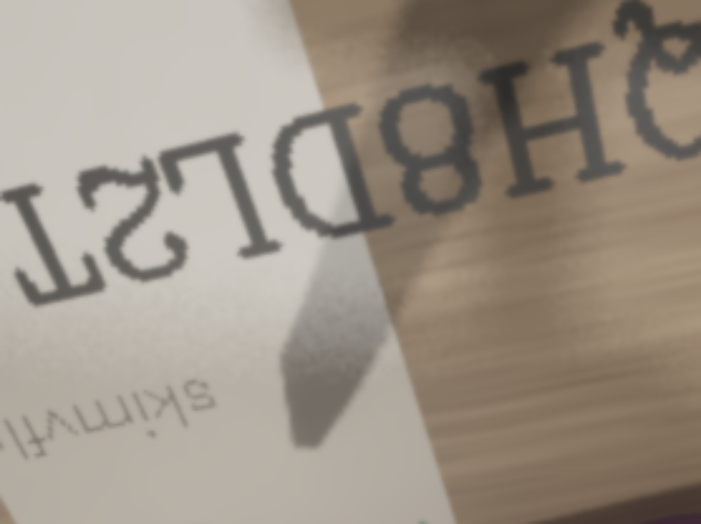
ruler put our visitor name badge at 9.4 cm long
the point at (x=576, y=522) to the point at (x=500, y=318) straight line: 4 cm
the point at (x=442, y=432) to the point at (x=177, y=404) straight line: 4.4 cm
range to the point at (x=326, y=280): 13.8 cm
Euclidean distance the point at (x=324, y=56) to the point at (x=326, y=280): 3.2 cm
